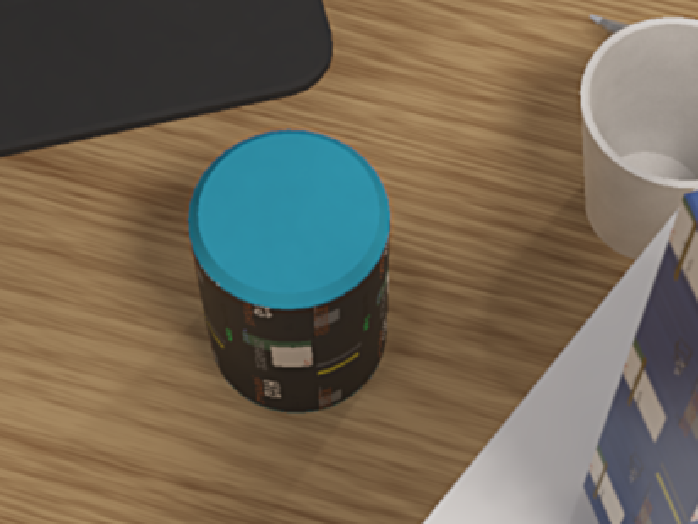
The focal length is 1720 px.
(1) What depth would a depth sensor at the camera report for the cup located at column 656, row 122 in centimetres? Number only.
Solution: 73.9
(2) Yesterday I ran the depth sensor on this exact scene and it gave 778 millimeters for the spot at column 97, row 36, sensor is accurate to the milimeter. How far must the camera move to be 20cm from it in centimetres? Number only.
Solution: 57.8
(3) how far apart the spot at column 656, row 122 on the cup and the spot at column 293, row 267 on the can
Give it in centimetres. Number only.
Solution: 20.7
